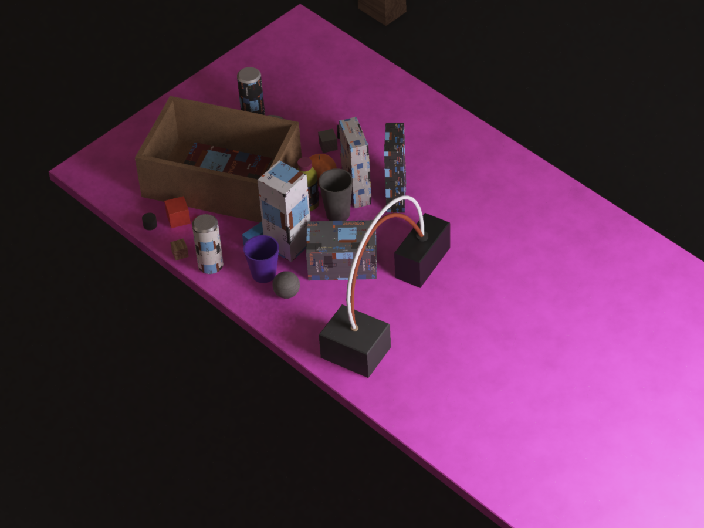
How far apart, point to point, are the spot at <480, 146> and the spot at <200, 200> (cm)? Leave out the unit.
63
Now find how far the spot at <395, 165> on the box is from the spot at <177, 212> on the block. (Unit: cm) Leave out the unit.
48
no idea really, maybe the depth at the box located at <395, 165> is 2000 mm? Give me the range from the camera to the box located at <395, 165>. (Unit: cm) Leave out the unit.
426
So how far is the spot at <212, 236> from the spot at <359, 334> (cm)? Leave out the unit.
39
